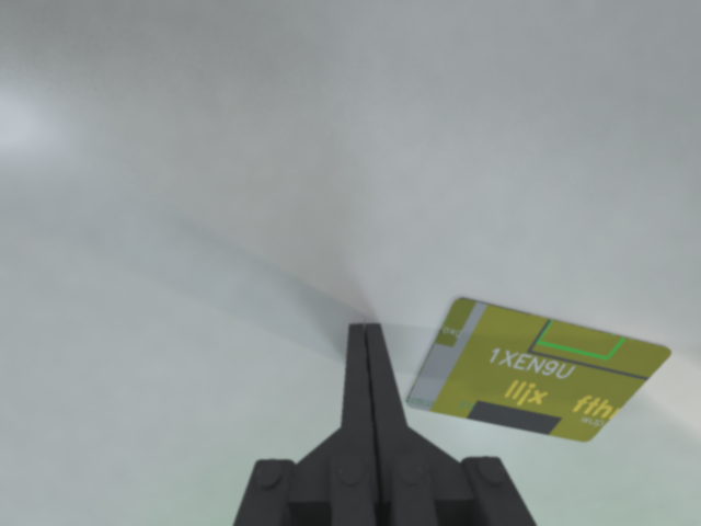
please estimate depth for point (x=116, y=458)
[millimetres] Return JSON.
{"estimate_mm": 128}

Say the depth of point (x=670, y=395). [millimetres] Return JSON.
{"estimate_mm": 108}

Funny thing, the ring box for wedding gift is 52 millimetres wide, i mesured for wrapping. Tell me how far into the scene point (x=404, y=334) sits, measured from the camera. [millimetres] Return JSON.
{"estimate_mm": 97}

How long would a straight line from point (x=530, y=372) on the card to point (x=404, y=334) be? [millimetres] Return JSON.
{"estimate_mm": 52}

